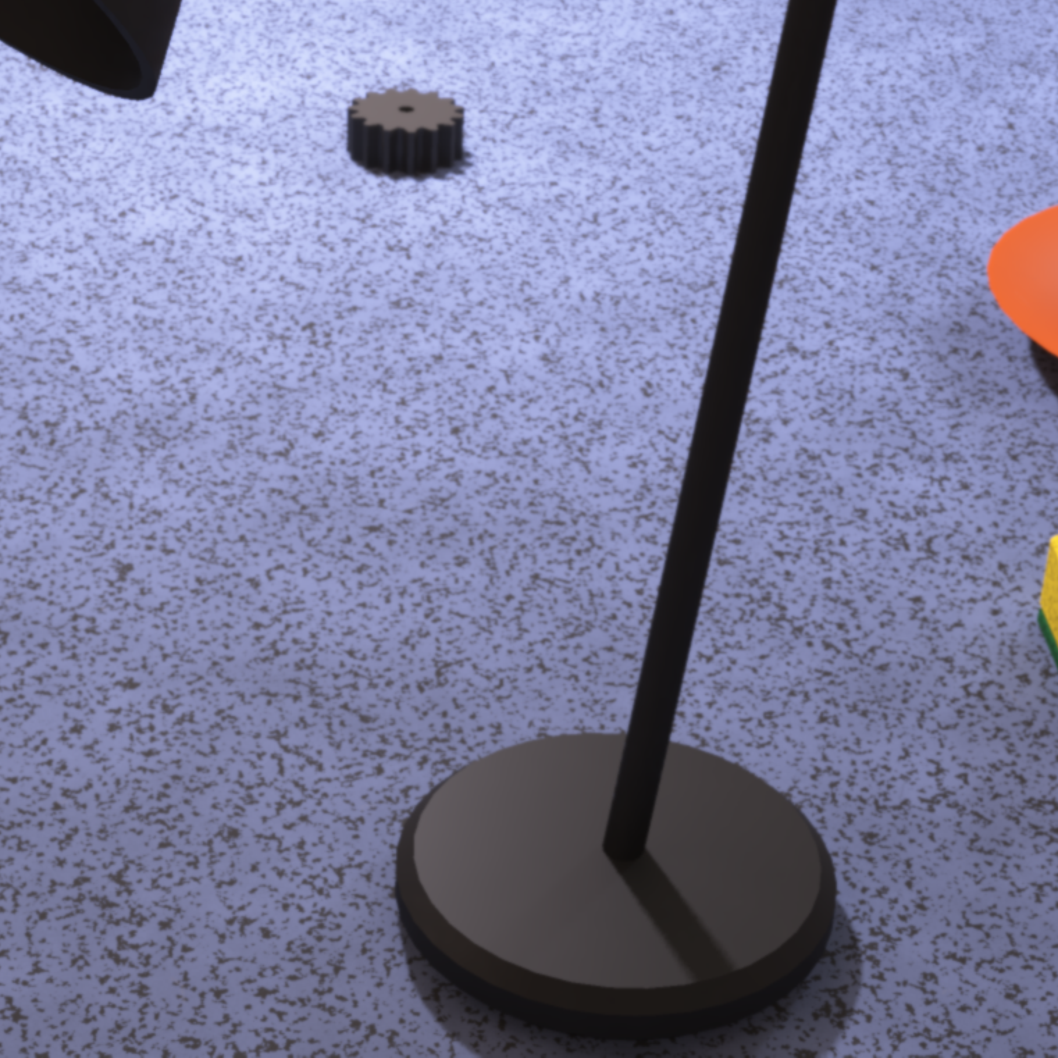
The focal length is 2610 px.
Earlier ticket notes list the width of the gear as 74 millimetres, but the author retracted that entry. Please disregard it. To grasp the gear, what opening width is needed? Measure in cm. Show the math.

Depth: about 119.1 cm
Opposite edges: (346, 132), (463, 132)
Apparent size = 463 - 346 = 117 px
Physical size = depth * apparent size / focal length = 119.1 * 117 / 2610 = 5.3 cm
